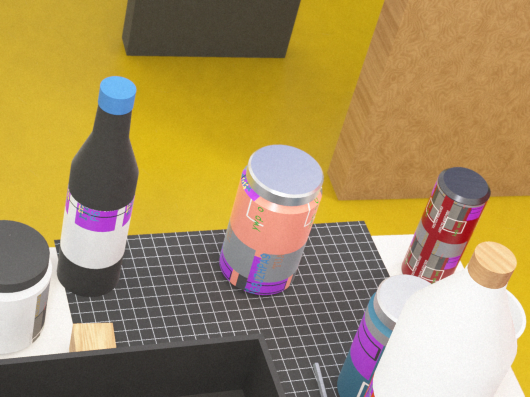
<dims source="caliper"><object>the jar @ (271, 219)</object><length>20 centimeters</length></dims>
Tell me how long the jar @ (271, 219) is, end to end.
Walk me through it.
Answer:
Actual span = 20.0 cm, as given
No estimate is needed, so the answer is 20.0 cm.
